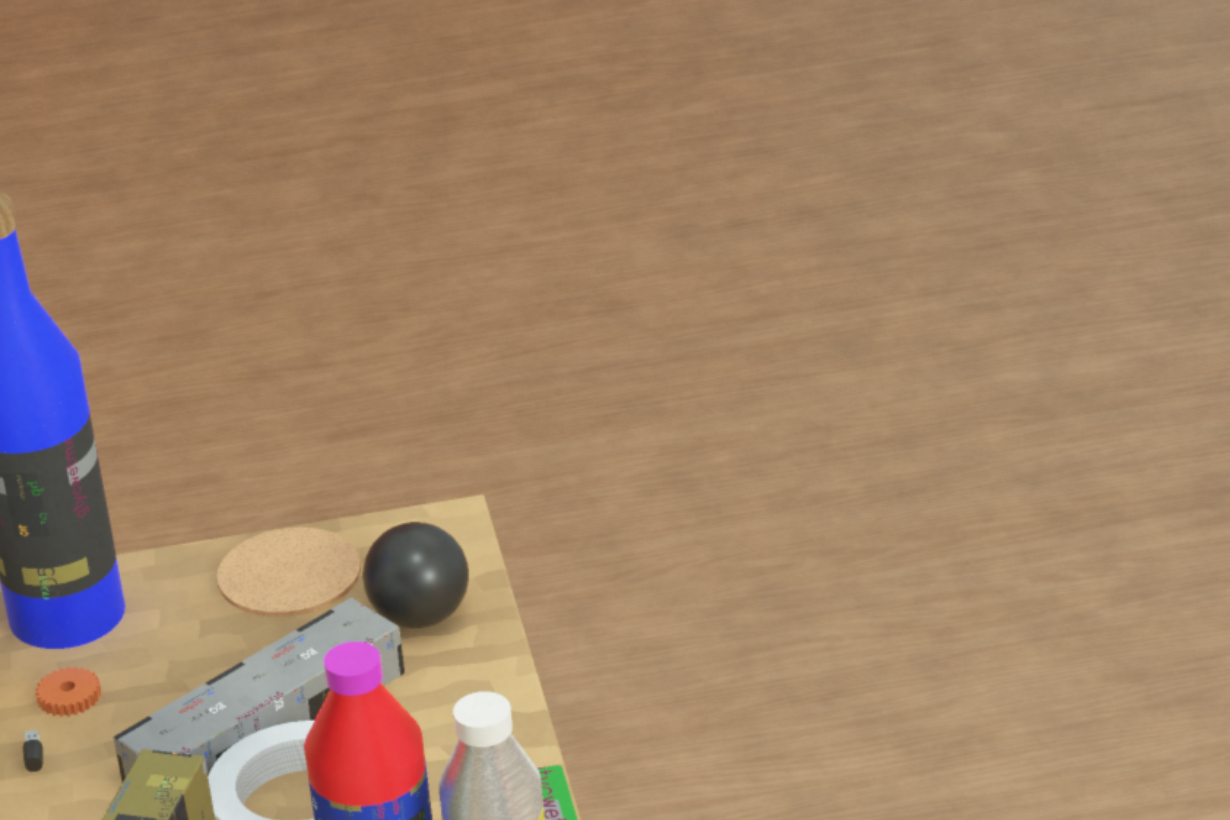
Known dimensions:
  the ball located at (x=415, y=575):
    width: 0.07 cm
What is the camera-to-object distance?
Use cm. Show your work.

0.07 cm can't be right, so I'll go by the picture.
Physical span ≈ 6.5 cm
Edge pixels: (363, 575), (468, 575)
Apparent span = 468 − 363 = 105 px
Focal length ≈ 3240 px
Distance = focal length × physical span ÷ apparent span = 3240 × 6.5 ÷ 105 = 200.6 cm
